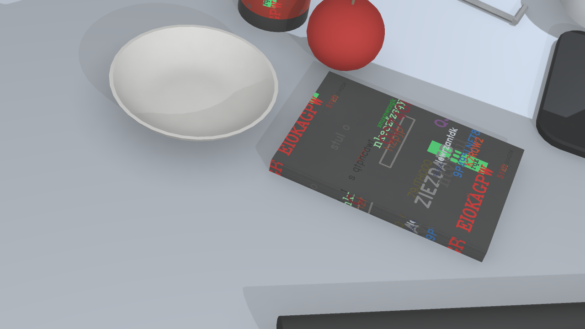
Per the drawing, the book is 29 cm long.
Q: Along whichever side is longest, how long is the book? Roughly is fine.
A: 29 cm
